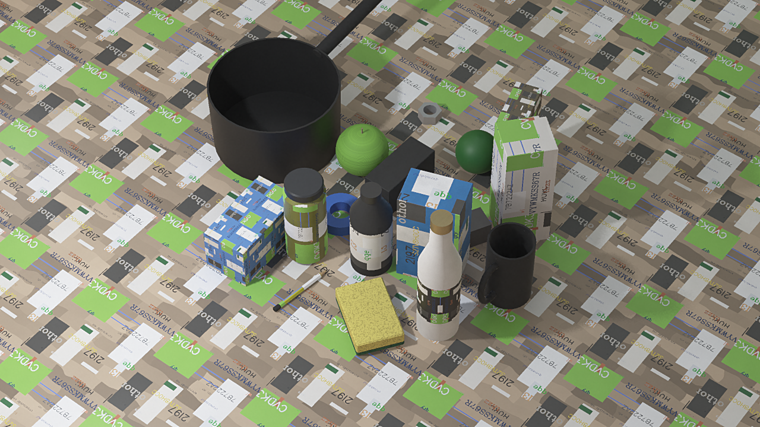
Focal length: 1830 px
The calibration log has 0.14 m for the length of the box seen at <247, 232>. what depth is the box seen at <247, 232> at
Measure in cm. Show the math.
Actual size ~ 14.0 cm (from the question)
Opposite edges: (215, 269), (282, 197)
Size in the image = sqrt((282 - 215)**2 + (269 - 197)**2) = 98 px
Distance = focal length * actual size / size in the image = 1830 * 14.0 / 98 = 261.4 cm
